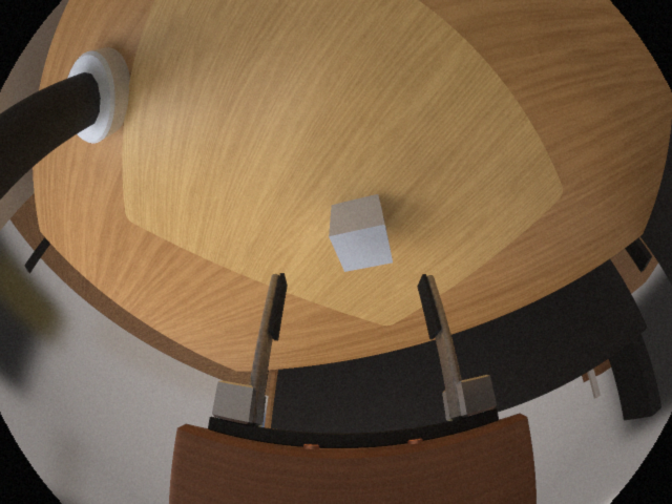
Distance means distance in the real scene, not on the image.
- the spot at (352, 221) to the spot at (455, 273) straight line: 15.9 centimeters
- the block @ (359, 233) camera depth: 15.8 centimeters
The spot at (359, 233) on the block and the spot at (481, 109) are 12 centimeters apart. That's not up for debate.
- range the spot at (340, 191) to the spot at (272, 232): 7.1 centimeters
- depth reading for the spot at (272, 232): 19.5 centimeters
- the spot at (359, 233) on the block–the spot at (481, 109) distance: 12 centimeters
